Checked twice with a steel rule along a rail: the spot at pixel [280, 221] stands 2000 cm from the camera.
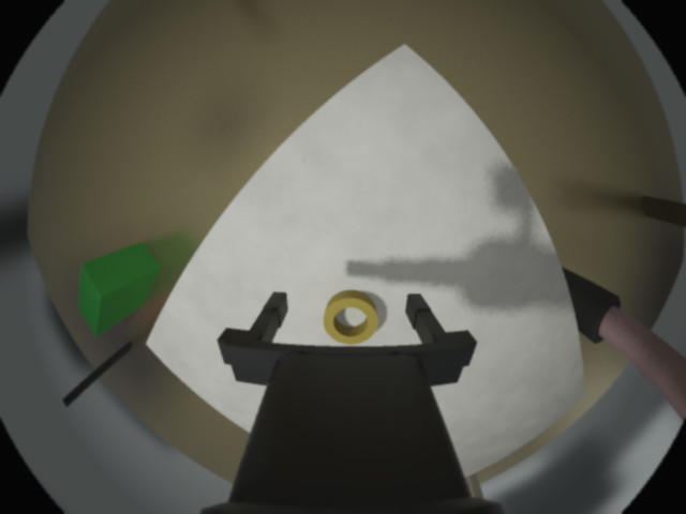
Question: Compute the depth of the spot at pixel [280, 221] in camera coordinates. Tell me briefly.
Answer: That 2000 cm doesn't fit this picture. I'd estimate 20.9 cm.

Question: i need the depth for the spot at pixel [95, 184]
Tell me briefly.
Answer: Roughly 114.3 cm.

